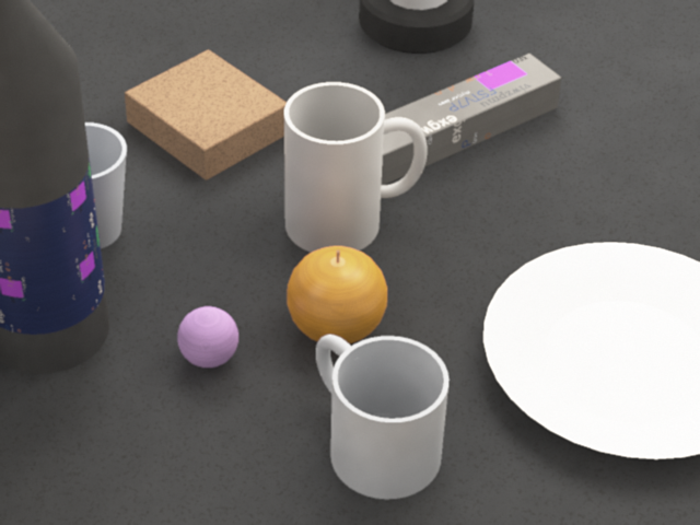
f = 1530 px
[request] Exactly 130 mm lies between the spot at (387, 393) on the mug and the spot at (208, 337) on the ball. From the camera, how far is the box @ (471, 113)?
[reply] The depth is 1250 mm.
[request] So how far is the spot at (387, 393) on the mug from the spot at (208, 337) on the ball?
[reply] 130 mm
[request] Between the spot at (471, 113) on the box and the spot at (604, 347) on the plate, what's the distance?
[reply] It comes to 251 mm.
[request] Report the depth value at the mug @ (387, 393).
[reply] 1037 mm.
